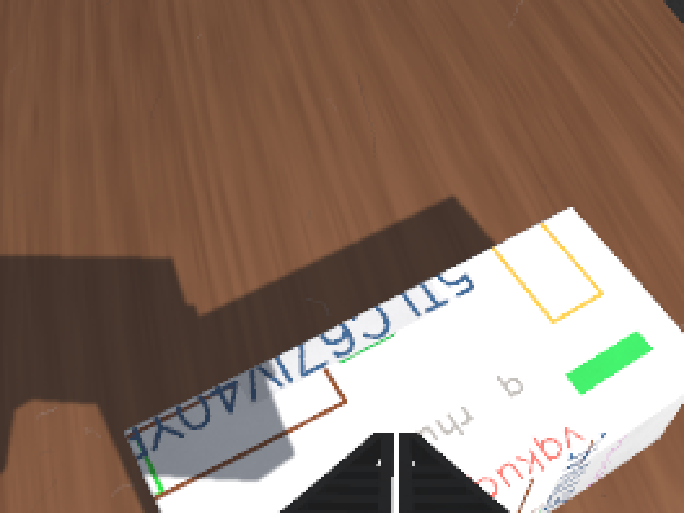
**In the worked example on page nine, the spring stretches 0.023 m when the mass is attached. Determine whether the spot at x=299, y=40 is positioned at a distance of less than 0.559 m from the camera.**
Yep

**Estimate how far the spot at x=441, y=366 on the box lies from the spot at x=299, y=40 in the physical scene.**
Approx. 0.278 m

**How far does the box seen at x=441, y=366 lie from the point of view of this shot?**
Approx. 0.272 m

